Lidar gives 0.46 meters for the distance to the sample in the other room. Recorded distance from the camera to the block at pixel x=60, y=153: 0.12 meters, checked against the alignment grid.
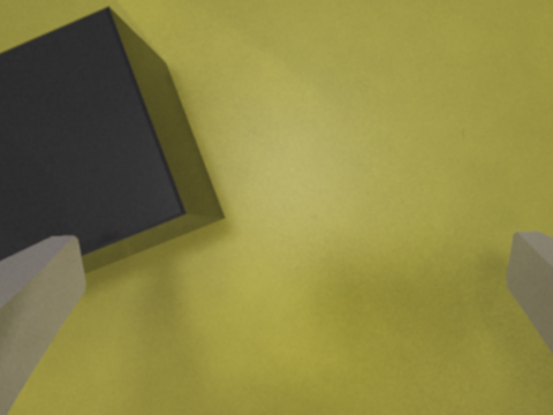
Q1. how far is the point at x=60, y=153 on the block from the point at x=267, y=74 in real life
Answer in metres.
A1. Roughly 0.067 m

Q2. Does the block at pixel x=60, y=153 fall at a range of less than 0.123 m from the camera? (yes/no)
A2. Yes

